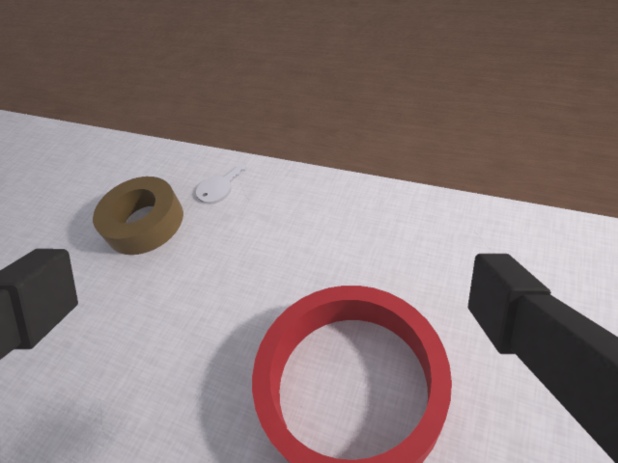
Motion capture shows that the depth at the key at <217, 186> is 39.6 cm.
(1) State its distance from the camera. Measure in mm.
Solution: 396 millimeters
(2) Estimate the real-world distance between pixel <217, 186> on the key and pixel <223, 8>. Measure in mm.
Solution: 2536 millimeters
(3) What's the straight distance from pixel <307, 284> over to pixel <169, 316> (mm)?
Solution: 106 millimeters
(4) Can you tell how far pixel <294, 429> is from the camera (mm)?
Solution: 261 millimeters
